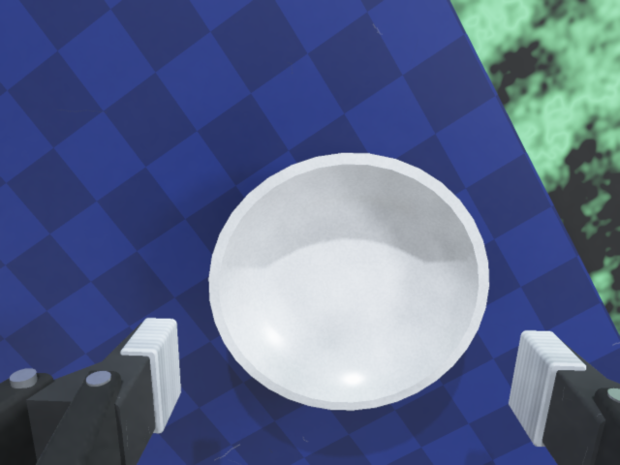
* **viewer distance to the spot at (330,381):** 15 centimeters
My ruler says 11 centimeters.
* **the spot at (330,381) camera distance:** 11 centimeters
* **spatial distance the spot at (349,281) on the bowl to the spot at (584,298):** 6 centimeters
